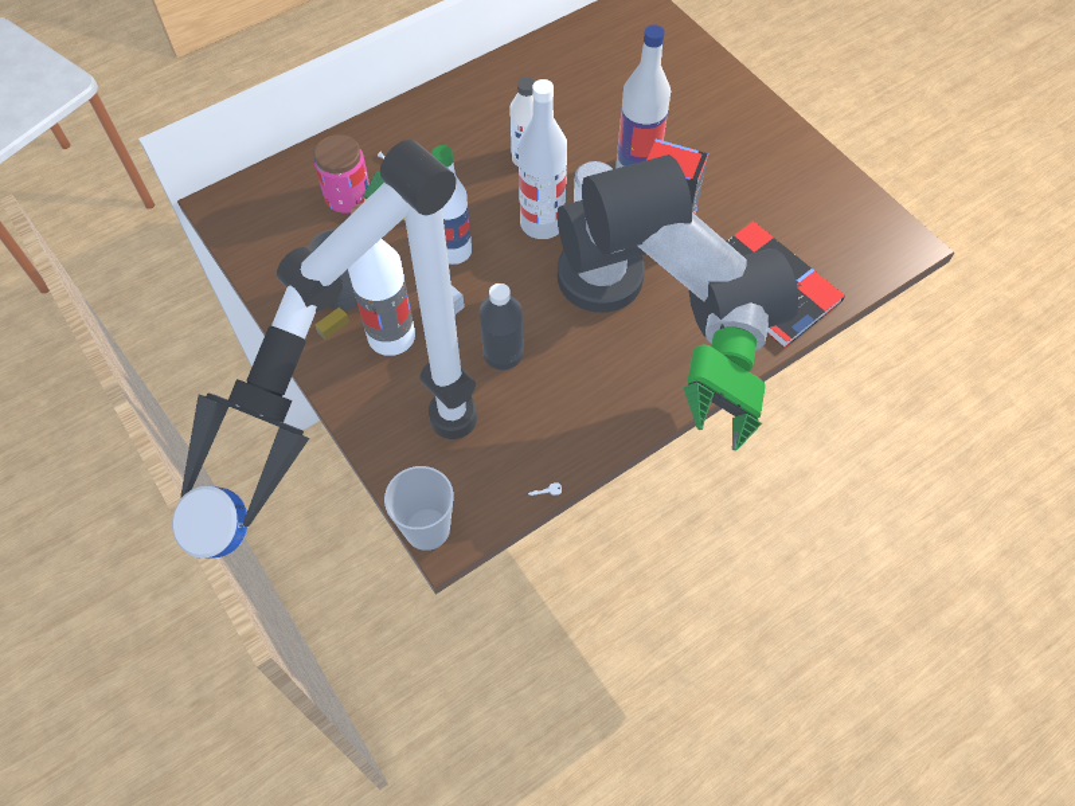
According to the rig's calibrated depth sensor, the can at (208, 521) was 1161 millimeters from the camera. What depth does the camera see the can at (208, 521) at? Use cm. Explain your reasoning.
Distance from the camera = 116.1 cm (as stated)
There's nothing to calculate: the depth is 116.1 cm.
